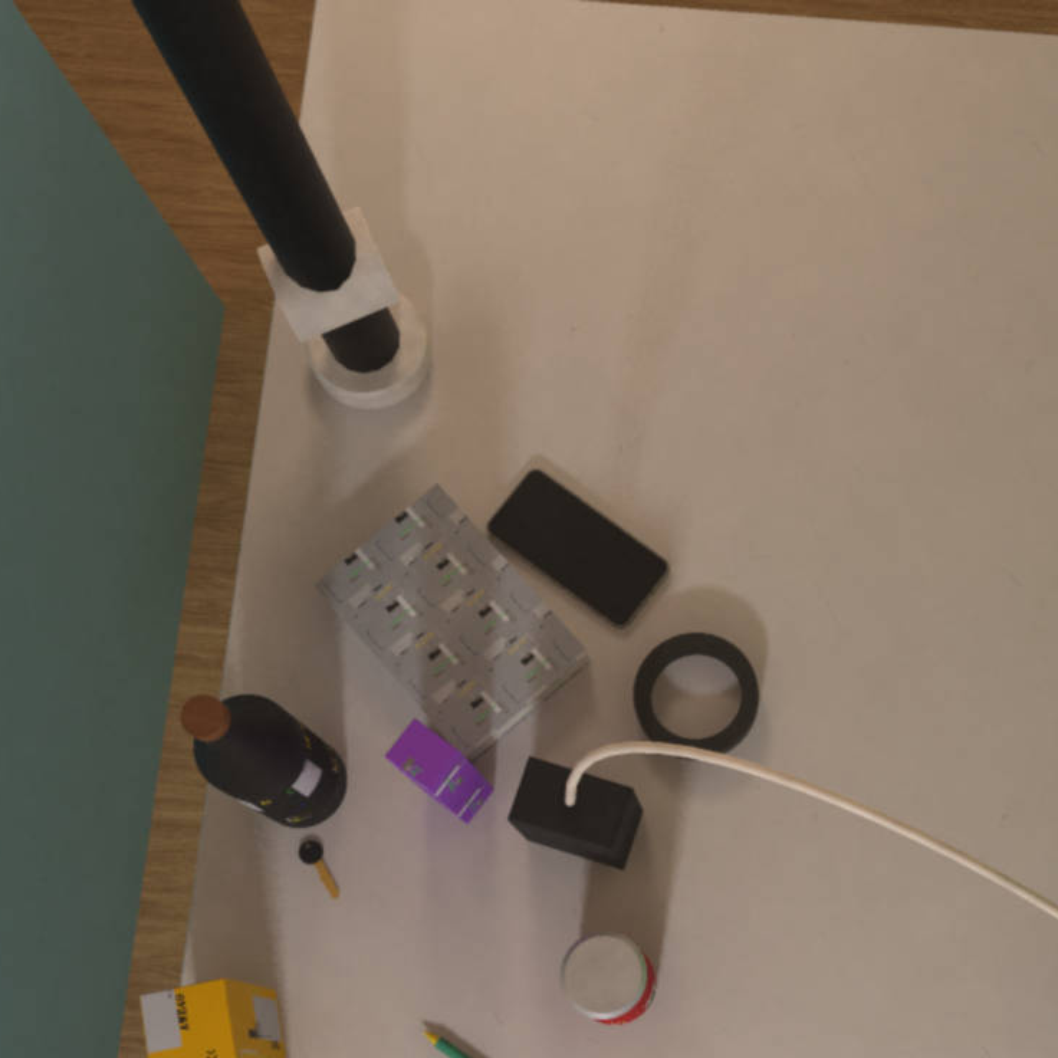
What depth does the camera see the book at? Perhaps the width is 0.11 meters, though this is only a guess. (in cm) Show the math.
Real size ≈ 13.2 cm
Endpoints: (393, 675), (514, 569)
Apparent size = sqrt((514 - 393)^2 + (675 - 569)^2) = 161 px
Focal length ≈ 2080 px
Distance from the camera = focal length * real size / apparent size = 2080 * 13.2 / 161 = 170.5 cm
